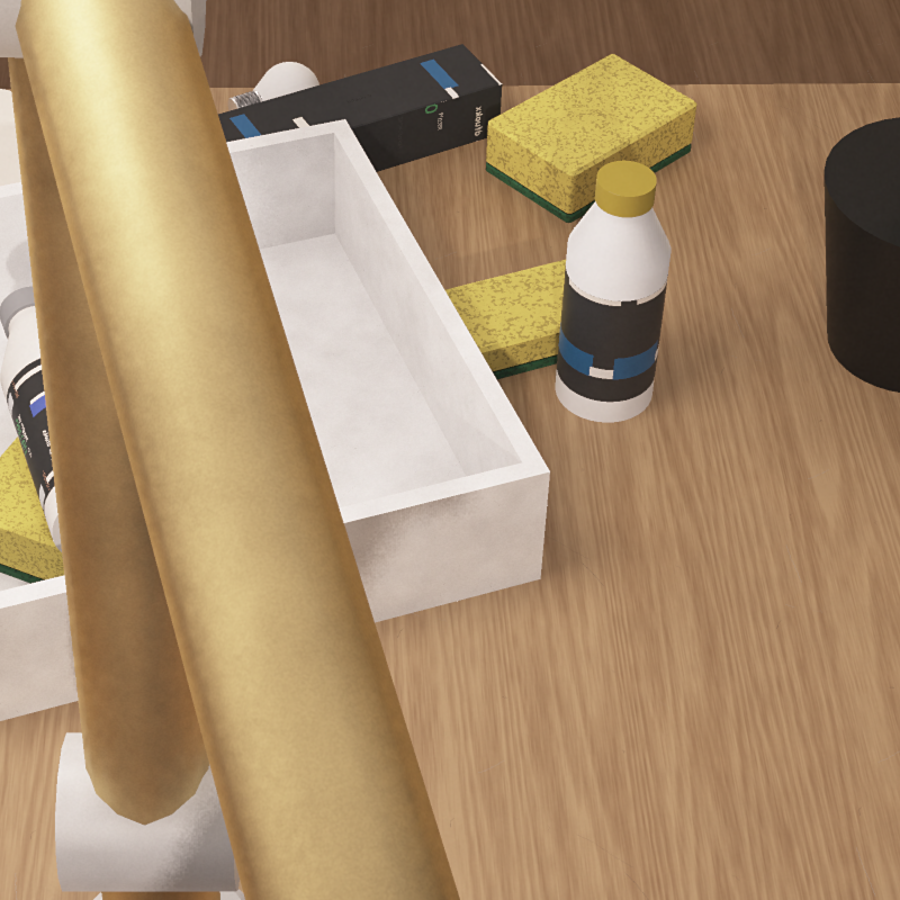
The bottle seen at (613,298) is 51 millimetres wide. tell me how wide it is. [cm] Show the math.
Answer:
Actual size = 5.1 cm (as stated)
Answer: 5.1 cm
